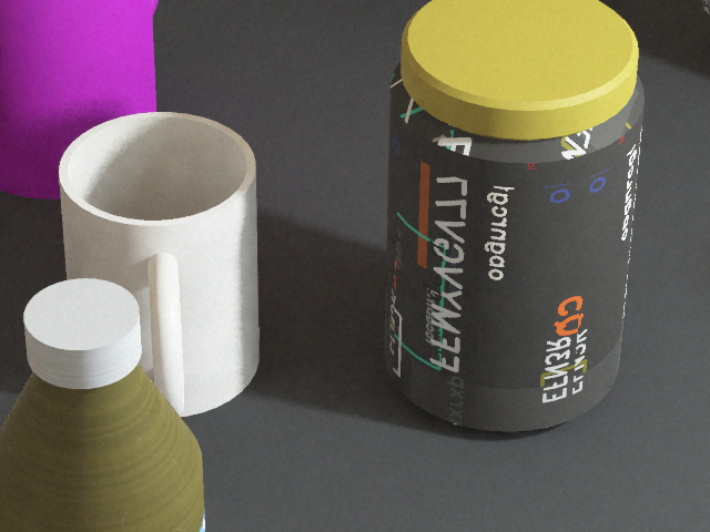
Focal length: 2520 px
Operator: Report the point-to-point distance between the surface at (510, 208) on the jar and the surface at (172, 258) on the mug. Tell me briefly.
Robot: I'd say 0.115 m.
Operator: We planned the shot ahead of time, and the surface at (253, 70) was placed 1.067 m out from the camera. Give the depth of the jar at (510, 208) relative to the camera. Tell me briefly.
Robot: Depth: 0.818 m.
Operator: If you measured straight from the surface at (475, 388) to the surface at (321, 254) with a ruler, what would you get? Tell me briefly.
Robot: It comes to 0.122 m.
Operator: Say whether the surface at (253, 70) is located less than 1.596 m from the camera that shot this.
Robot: yes
